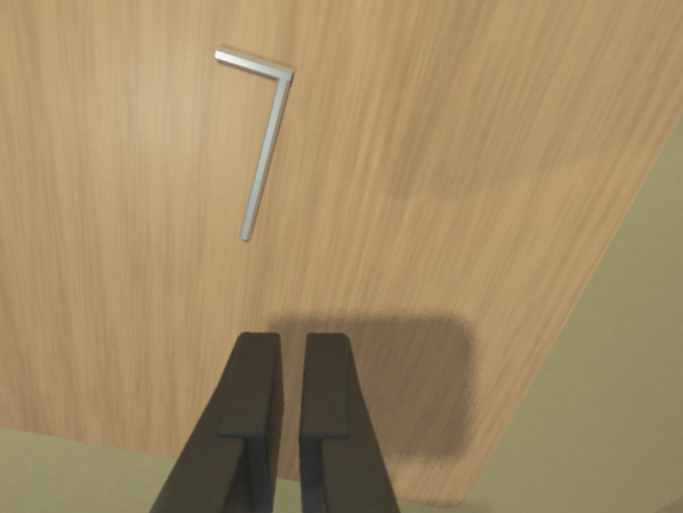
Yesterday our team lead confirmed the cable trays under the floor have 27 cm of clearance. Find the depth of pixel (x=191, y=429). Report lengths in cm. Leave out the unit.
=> 28.8
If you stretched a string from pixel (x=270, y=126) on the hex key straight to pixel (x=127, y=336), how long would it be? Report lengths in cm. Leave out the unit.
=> 12.9
